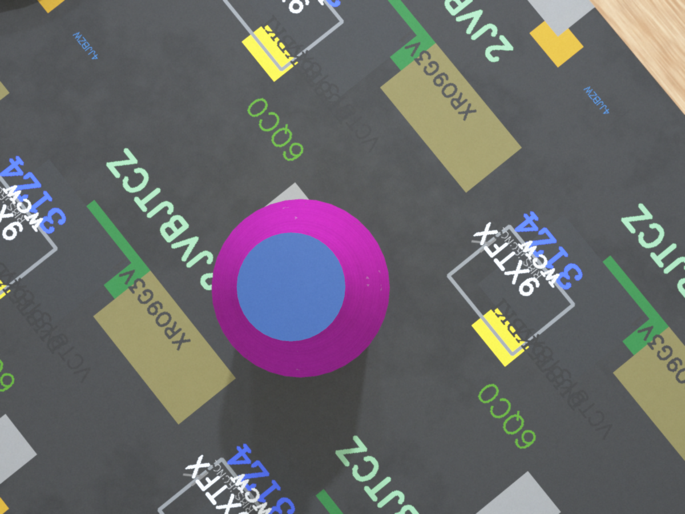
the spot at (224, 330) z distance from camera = 25.6 cm.
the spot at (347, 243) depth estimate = 24.3 cm.
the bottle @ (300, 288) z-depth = 21 cm.
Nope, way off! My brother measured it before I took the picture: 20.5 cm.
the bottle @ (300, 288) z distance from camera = 20.5 cm.
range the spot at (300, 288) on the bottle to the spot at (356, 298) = 3.1 cm.
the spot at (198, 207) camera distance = 35.9 cm.
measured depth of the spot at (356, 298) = 23.1 cm.
